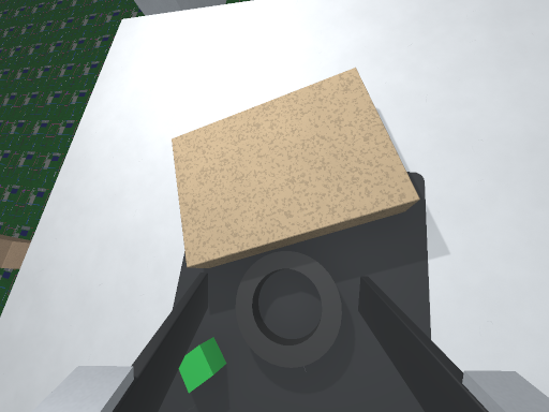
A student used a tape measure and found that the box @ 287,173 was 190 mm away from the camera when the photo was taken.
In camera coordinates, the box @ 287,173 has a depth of 190 mm.
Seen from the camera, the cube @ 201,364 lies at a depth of 179 mm.
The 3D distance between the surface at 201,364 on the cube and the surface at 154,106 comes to 295 mm.
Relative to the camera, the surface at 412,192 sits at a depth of 164 mm.
